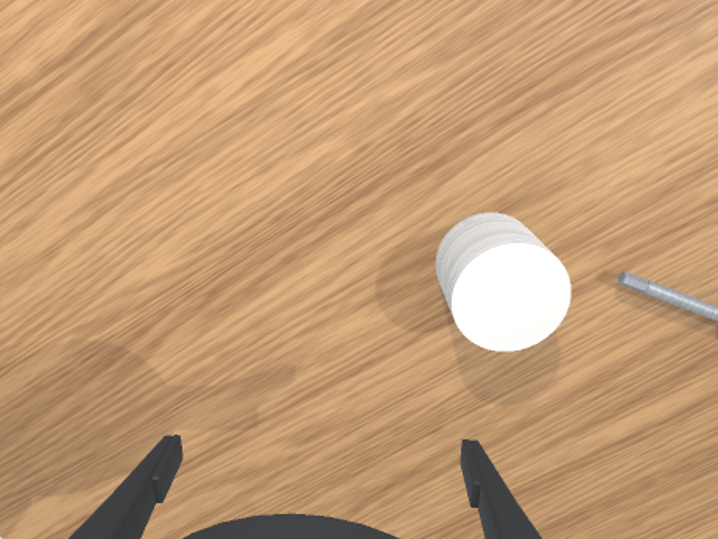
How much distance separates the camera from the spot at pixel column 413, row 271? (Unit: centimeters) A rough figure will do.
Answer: 21 centimeters
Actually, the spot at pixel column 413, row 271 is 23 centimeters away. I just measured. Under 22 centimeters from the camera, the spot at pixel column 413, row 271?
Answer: no
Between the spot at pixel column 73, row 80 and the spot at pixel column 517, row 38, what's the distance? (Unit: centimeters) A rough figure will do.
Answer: 16 centimeters
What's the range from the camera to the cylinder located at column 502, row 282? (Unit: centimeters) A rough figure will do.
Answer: 19 centimeters
